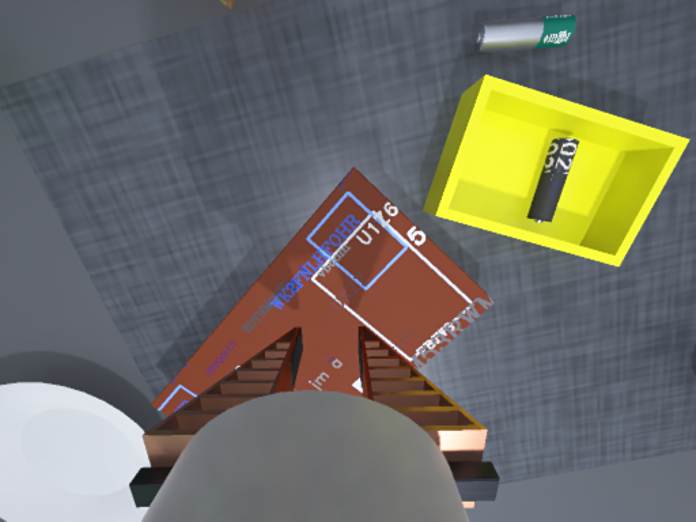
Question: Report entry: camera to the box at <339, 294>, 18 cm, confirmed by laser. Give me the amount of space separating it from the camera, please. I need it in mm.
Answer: 180 millimeters.

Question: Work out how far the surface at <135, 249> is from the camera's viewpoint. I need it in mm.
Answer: 200 millimeters.

